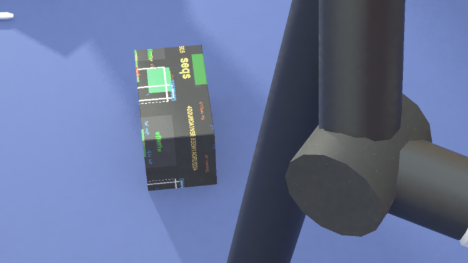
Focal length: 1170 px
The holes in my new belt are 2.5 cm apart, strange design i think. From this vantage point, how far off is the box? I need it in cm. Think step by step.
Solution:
Real span ≈ 7.0 cm
Edge pixels: (140, 120), (211, 114)
Apparent span = √((211 - 140)² + (120 - 114)²) = 71 px
Distance from the camera = focal length × real span / apparent span = 1170 × 7.0 / 71 = 115.4 cm
